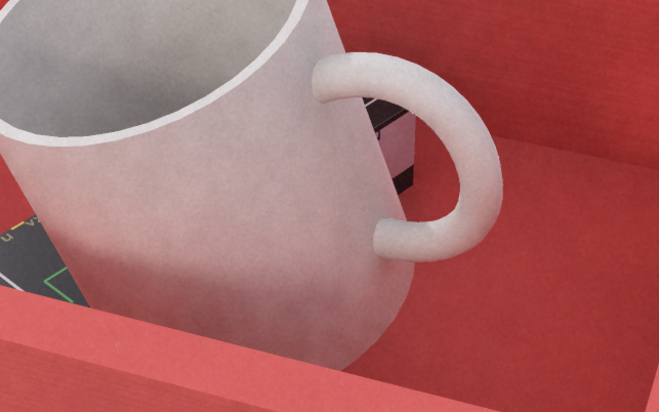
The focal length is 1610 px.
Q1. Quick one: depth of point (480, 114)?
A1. approximately 555 millimetres

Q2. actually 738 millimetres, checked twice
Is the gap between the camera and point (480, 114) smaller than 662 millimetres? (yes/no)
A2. no

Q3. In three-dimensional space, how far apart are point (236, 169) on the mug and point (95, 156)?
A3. approximately 41 millimetres

